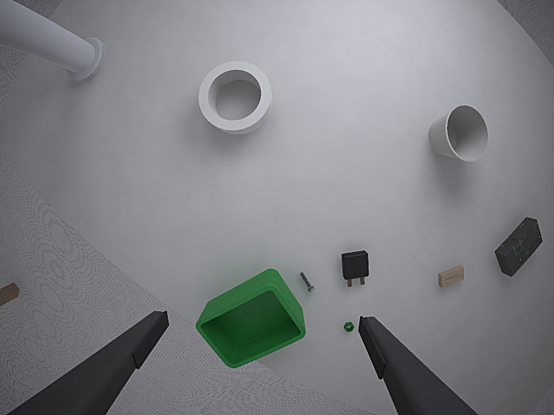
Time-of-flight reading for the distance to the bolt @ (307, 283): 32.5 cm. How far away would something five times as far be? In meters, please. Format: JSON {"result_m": 1.625}
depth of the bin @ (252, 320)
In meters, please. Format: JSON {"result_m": 0.336}
